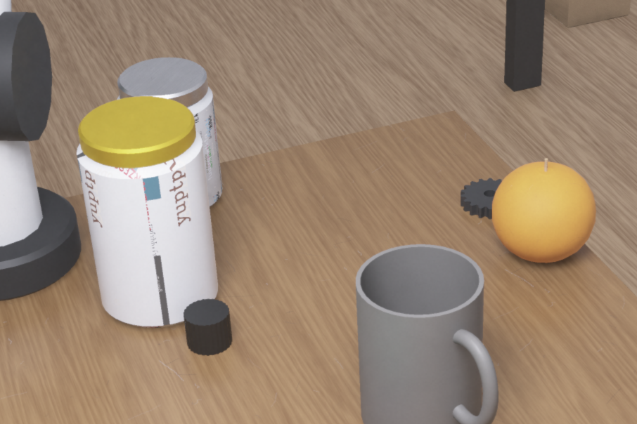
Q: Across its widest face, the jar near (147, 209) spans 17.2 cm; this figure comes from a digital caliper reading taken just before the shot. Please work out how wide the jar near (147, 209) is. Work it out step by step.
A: Real size ≈ 17.2 cm, as given
So the width is 17.2 cm.
